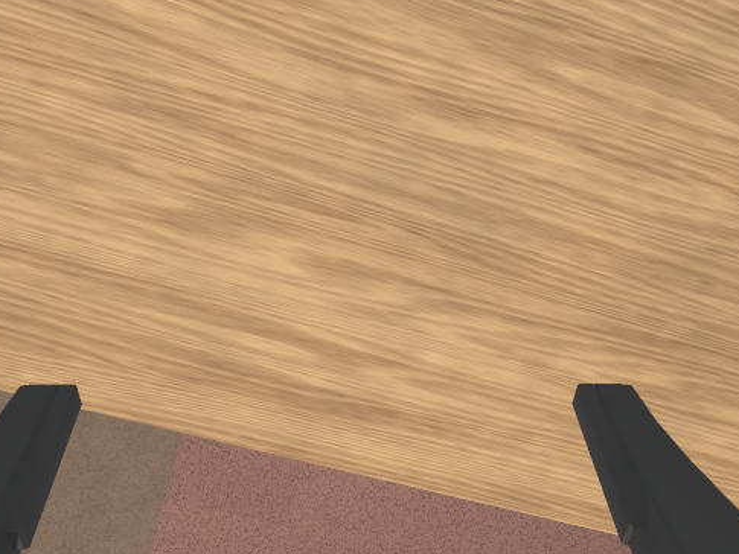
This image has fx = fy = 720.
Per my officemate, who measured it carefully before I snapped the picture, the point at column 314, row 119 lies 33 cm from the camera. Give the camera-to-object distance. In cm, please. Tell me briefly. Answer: The camera is separated from the point at column 314, row 119 by 33 cm.
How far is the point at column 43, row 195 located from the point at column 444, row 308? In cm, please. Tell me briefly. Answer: Straight-line distance, the point at column 43, row 195 to the point at column 444, row 308: 21.6 cm.
